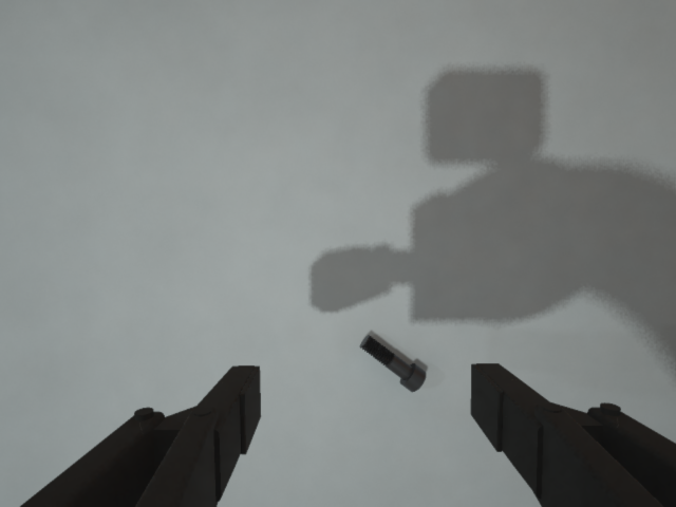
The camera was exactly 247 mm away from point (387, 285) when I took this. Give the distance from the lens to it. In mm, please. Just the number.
247
